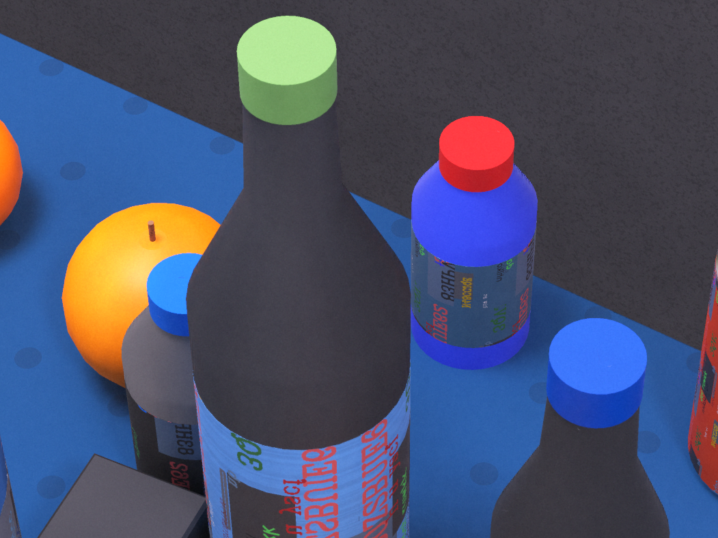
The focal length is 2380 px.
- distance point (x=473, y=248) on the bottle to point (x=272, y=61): 26.2 centimetres
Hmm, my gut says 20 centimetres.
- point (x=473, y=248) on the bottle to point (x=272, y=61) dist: 26.2 centimetres
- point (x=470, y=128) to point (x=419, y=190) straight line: 3.7 centimetres
